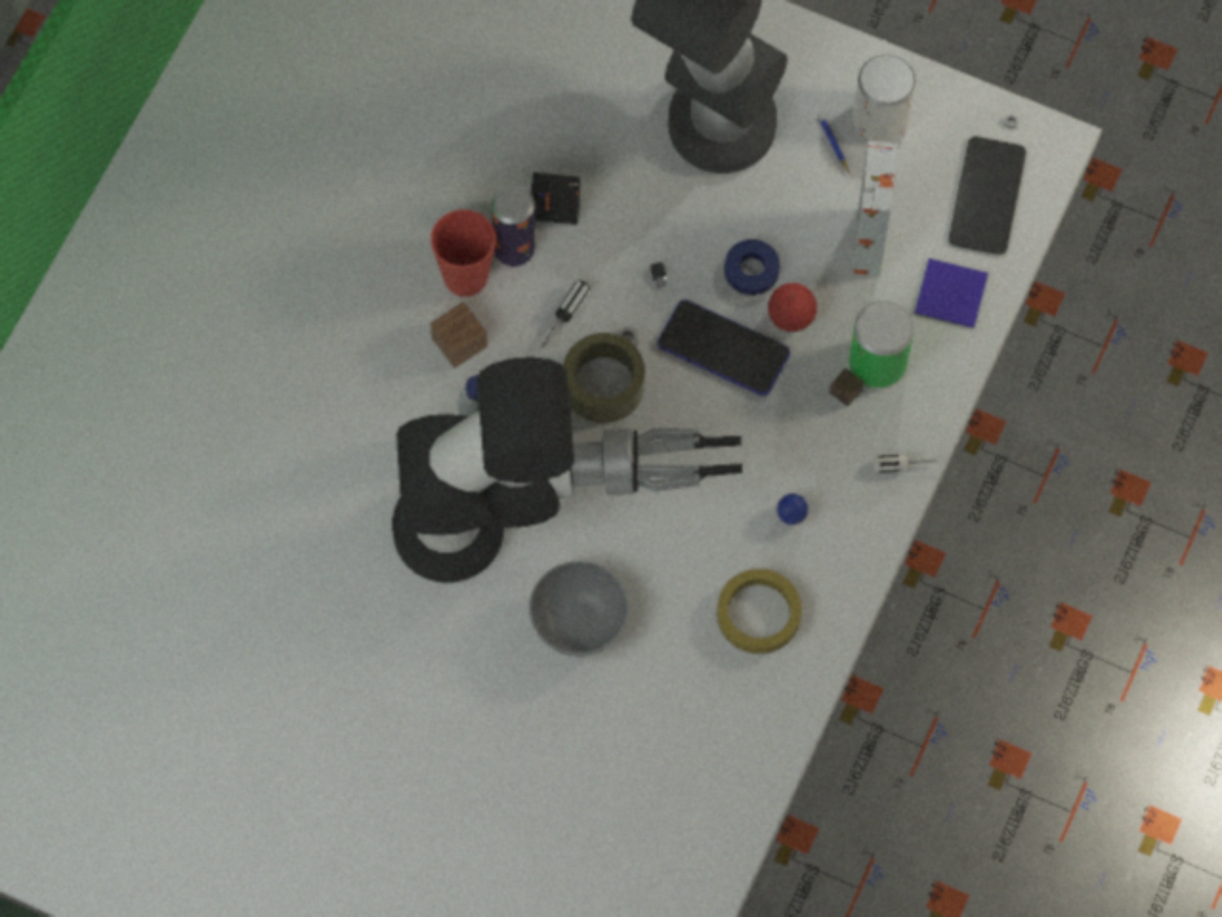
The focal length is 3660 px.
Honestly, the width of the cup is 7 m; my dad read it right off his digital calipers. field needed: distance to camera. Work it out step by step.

7 m can't be right, so I'll go by the picture.
Real span ≈ 7.3 cm
Opposite edges: (434, 254), (491, 254)
Span in the image = 491 - 434 = 57 px
Distance = focal length * real span / span in the image = 3660 * 7.3 / 57 = 468.7 cm
